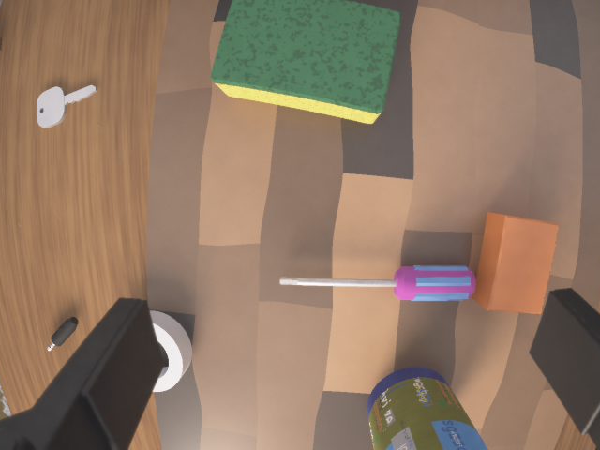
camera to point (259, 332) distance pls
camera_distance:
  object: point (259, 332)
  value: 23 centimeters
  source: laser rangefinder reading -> 23 centimeters
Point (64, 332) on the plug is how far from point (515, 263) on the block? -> 30.1 centimeters
